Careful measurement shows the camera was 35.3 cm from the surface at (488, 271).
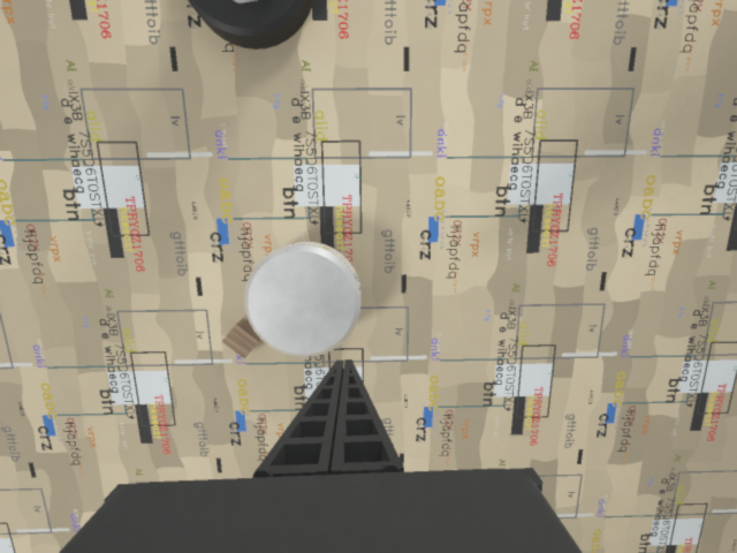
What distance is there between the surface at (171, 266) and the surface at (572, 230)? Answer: 44.6 cm
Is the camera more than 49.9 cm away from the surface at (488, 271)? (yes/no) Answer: no
